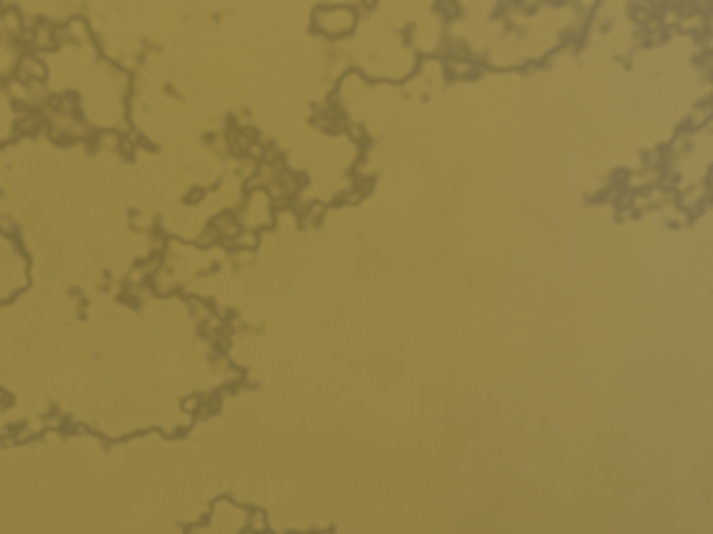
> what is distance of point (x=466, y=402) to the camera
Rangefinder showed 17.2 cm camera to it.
17.2 cm.
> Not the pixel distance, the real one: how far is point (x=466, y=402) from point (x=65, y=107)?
Approx. 6.3 cm.
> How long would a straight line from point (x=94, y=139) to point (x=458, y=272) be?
Approx. 4.7 cm.
